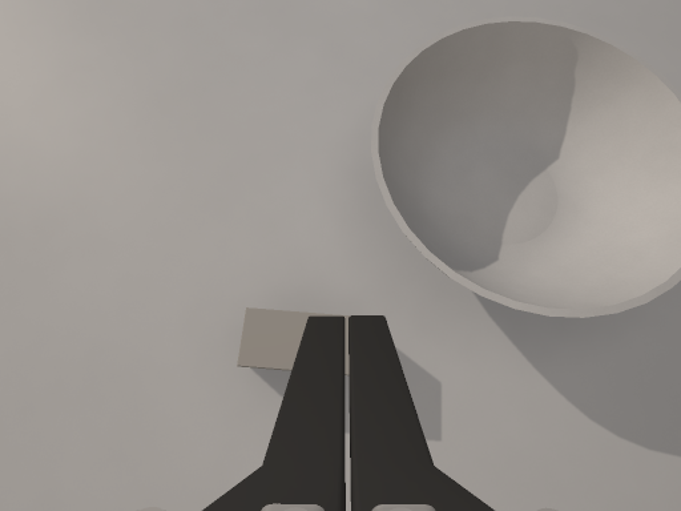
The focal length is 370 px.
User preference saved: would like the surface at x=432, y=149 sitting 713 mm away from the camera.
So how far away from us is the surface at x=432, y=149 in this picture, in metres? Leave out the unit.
0.196
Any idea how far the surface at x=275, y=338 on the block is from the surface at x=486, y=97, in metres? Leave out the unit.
0.164
